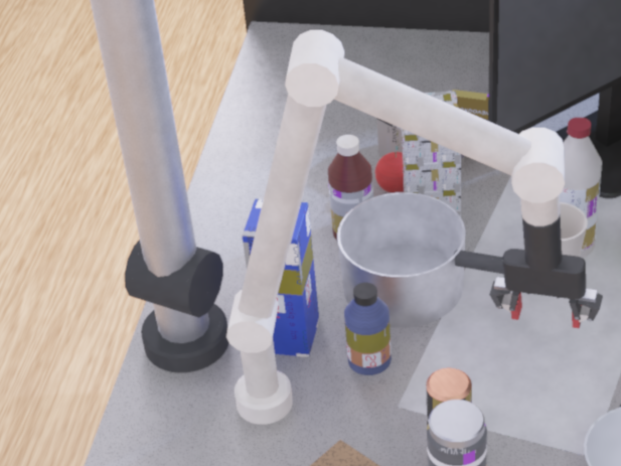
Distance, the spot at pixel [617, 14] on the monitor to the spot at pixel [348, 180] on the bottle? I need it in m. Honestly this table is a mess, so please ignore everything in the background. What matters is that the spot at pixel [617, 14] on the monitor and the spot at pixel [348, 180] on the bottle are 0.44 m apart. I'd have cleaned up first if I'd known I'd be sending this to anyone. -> 0.44 m
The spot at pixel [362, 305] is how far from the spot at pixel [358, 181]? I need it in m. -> roughly 0.24 m
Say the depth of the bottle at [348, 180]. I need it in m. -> roughly 1.95 m
